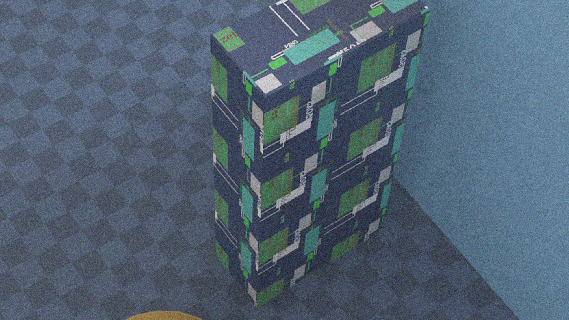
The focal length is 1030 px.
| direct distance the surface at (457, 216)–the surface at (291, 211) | 11.3 centimeters. |
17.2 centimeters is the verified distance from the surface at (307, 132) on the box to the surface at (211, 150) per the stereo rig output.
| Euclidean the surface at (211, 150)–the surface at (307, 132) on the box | 17.2 centimeters. |
